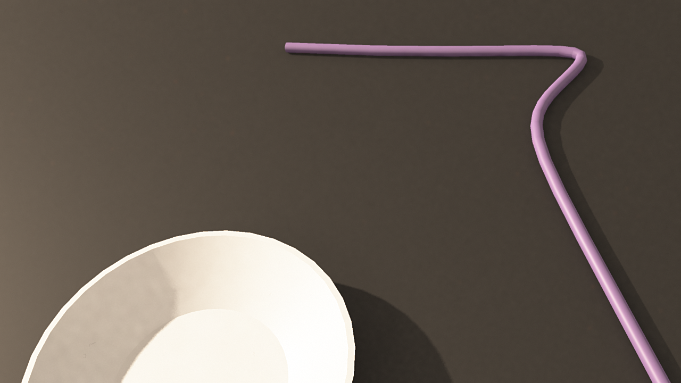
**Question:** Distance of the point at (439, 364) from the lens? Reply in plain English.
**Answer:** The range from the camera to the point at (439, 364) is 0.34 m.

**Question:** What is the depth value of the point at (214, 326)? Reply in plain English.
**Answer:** Seen from the camera, the point at (214, 326) lies at a depth of 0.36 m.

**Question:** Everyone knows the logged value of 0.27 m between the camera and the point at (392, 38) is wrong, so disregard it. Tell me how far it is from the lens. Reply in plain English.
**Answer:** The distance from the camera to the point at (392, 38) is 0.5 m.

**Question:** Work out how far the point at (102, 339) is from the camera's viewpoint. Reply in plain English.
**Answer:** The point at (102, 339) is at a depth of 0.36 m.

